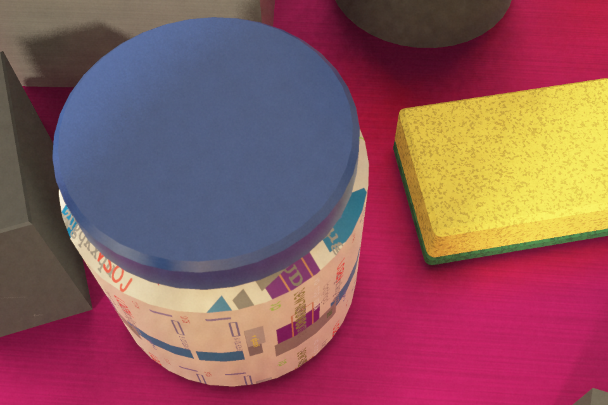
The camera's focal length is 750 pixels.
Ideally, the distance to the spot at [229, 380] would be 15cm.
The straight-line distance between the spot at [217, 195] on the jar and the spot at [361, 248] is 11cm.
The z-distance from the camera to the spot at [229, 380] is 25.2cm.
